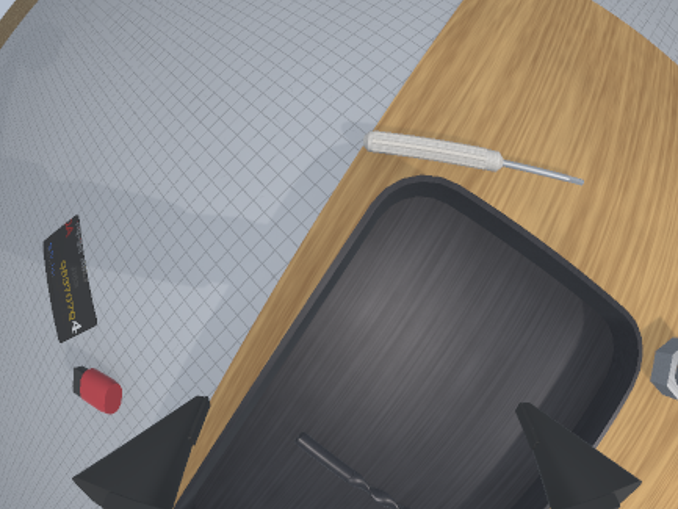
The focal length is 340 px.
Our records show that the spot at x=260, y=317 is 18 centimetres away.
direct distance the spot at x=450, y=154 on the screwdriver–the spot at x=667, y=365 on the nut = 18.3 centimetres.
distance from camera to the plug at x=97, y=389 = 17.1 centimetres.
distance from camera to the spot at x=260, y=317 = 18 centimetres.
